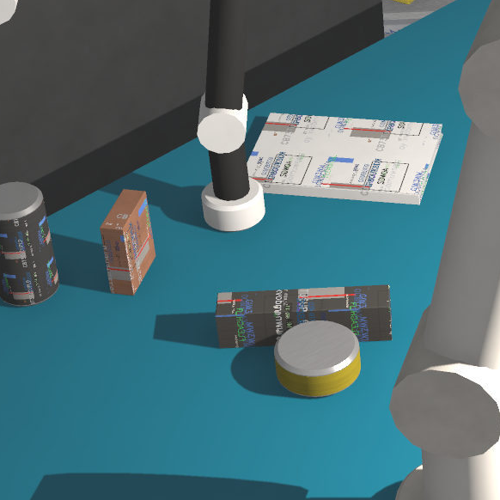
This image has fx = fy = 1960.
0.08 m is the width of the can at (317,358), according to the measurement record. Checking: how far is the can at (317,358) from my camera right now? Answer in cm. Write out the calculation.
Real size = 8.0 cm, as given
Edges: (275, 358), (359, 358)
Apparent size = 359 − 275 = 84 px
Distance from the camera = focal length × real size ÷ apparent size = 1960 × 8.0 ÷ 84 = 186.7 cm
